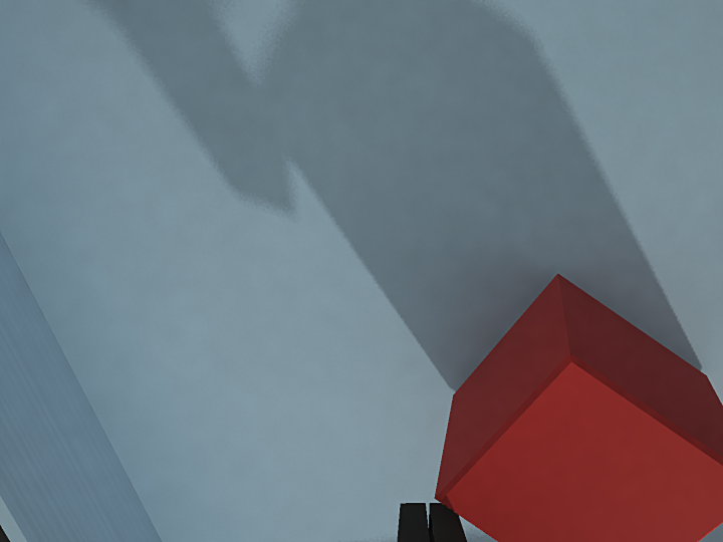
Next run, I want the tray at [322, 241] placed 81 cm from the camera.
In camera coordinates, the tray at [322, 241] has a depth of 14 cm.
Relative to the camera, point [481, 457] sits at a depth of 11 cm.
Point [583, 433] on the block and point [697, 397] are 3 cm apart.
